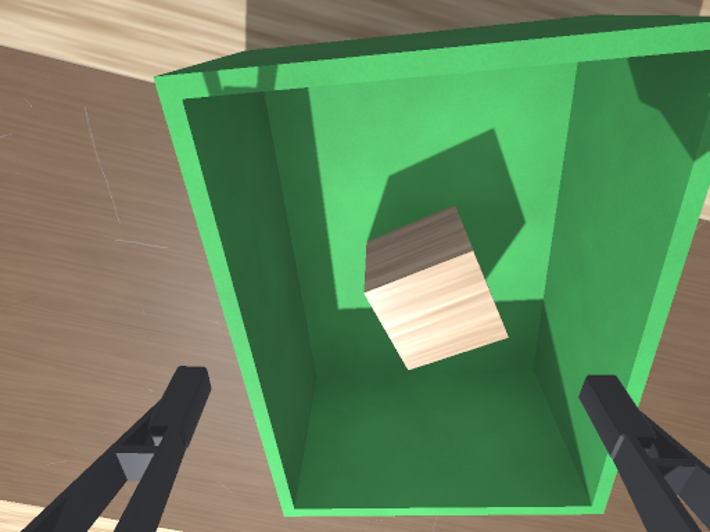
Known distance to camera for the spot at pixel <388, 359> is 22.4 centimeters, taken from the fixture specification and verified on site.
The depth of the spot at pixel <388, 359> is 22.4 centimeters.
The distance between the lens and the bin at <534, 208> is 18 centimeters.
